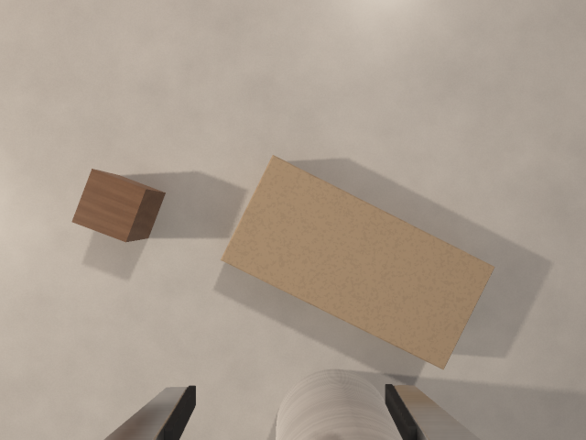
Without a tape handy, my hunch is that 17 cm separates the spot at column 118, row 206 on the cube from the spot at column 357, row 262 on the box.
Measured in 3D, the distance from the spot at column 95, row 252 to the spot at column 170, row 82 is 11.8 cm.
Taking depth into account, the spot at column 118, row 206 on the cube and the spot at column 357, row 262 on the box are 13.5 cm apart.
